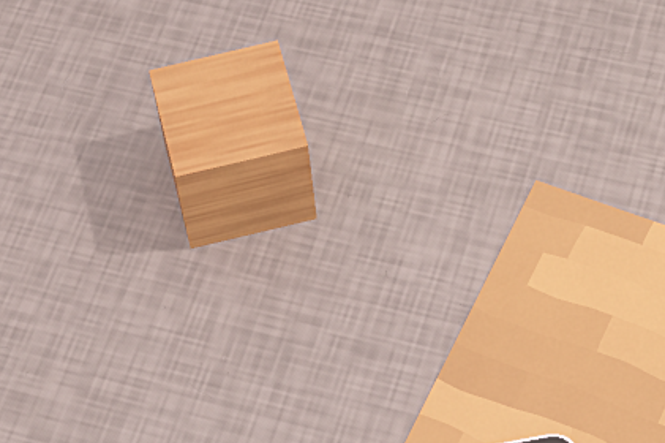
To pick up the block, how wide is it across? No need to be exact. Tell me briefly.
0.06 meters wide.
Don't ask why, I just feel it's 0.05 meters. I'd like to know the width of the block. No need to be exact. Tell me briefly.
Maybe 0.06 meters.
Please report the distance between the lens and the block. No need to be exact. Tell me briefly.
That's 0.97 meters.
